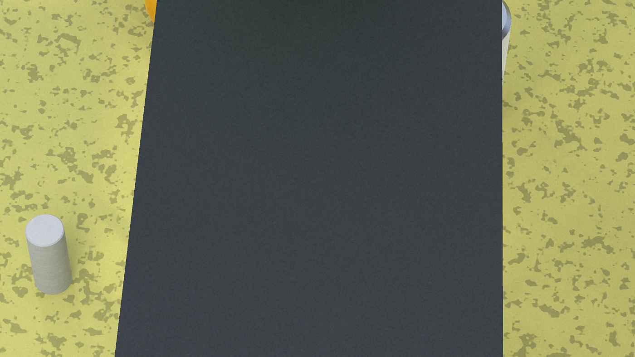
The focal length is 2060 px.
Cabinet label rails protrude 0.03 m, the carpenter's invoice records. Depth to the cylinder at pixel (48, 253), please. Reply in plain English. About 1.54 m.
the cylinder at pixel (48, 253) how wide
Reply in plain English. Just about 0.03 m.
